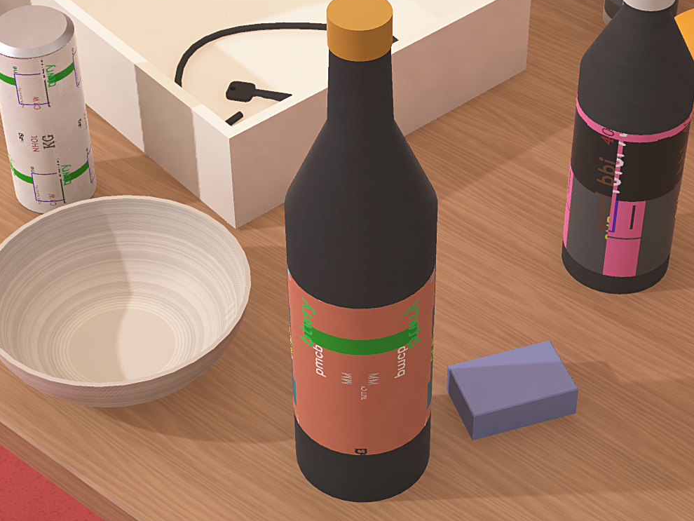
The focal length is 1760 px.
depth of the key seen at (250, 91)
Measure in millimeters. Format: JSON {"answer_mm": 1226}
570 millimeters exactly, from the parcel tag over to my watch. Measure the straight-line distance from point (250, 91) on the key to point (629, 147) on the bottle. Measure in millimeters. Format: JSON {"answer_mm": 322}
